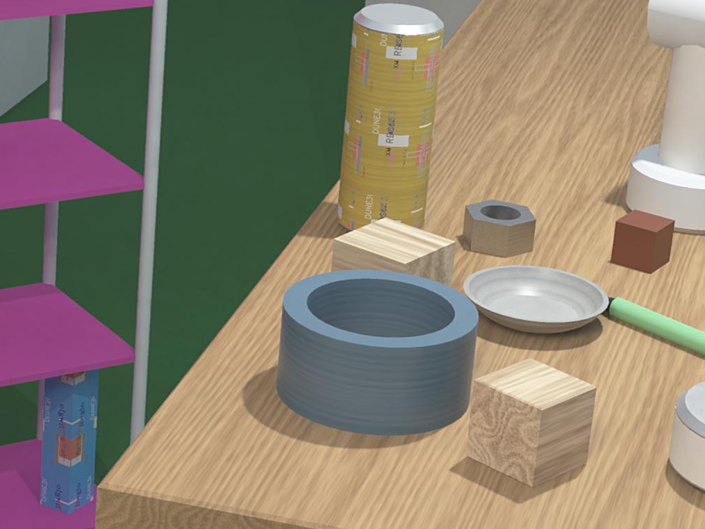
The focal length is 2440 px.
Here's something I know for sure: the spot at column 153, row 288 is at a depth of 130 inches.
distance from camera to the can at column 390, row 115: 55.4 inches
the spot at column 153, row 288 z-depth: 130 inches
